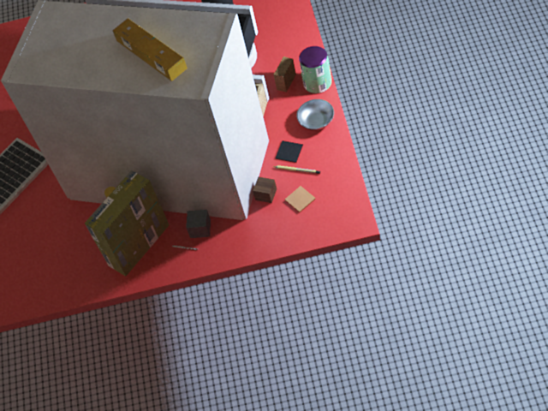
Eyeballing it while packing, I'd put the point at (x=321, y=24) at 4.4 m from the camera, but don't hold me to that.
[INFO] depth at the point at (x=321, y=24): 3.8 m.
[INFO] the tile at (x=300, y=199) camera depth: 2.5 m.
